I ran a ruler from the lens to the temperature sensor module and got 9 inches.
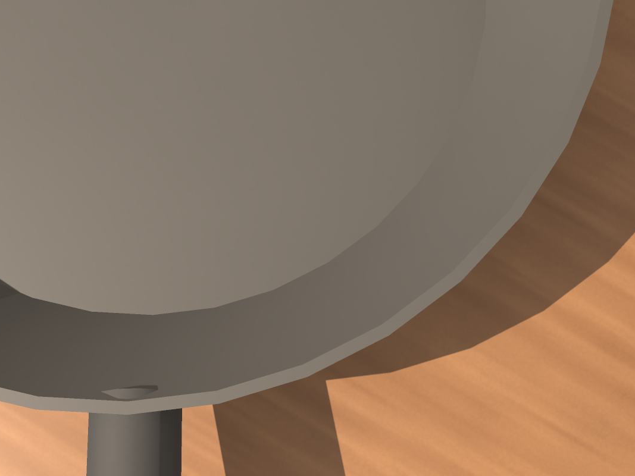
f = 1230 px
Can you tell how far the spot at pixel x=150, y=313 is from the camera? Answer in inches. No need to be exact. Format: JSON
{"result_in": 13}
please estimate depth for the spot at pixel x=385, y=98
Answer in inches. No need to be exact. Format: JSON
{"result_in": 13}
